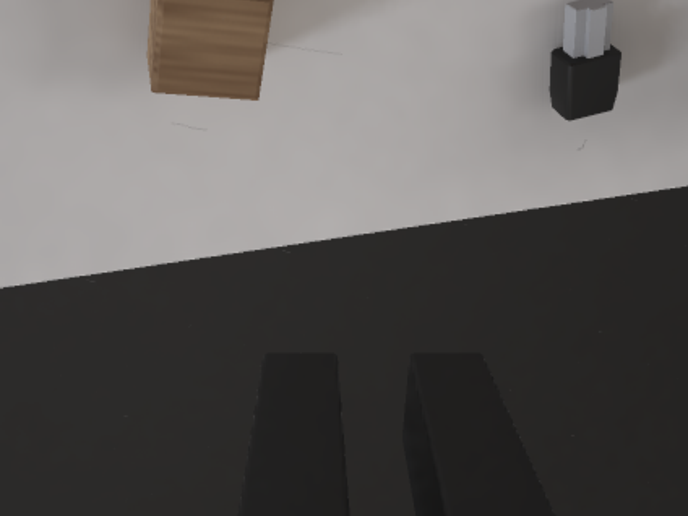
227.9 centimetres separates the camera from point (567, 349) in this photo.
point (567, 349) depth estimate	227.9 centimetres.
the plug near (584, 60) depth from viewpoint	31.1 centimetres.
